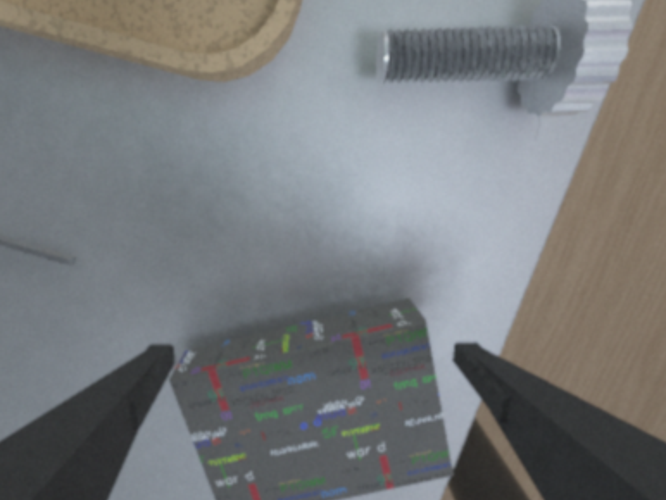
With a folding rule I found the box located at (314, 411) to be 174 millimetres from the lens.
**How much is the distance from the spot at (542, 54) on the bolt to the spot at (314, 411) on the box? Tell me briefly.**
I get 158 millimetres.

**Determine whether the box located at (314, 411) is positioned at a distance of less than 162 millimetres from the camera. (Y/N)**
N.

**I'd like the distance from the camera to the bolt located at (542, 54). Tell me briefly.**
The depth is 149 millimetres.

